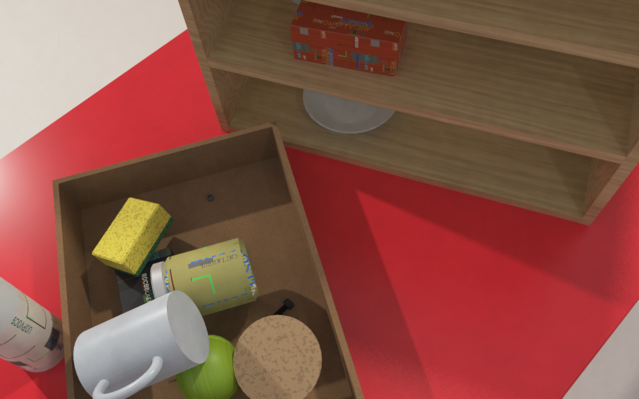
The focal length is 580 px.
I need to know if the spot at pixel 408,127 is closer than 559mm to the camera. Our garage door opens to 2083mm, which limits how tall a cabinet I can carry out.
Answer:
No.
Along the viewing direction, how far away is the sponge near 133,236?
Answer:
703mm.
